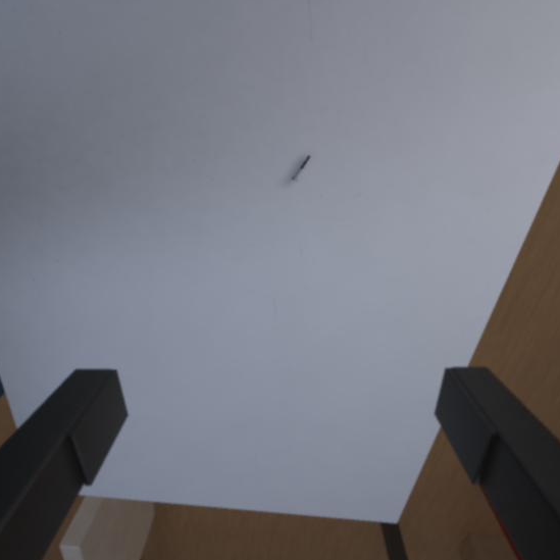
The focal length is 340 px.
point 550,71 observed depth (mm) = 261
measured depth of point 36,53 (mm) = 263
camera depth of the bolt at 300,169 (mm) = 292
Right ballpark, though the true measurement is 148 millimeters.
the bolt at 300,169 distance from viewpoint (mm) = 148
